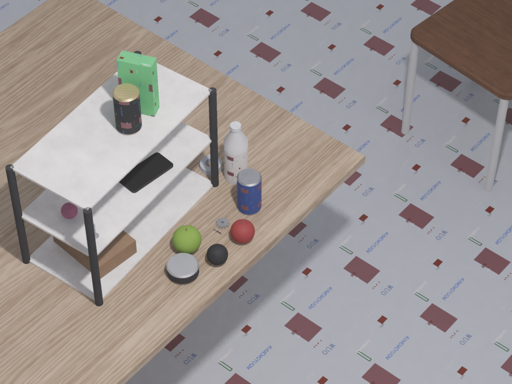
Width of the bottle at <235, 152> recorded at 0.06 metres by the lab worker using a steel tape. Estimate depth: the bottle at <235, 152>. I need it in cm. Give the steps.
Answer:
Real size ≈ 6.0 cm (given)
Opposite edges: (223, 152), (247, 152)
Size in pixels = 247 - 223 = 24 px
Focal length ≈ 1420 px
Distance from the camera = focal length * real size / size in pixels = 1420 * 6.0 / 24 = 355.0 cm
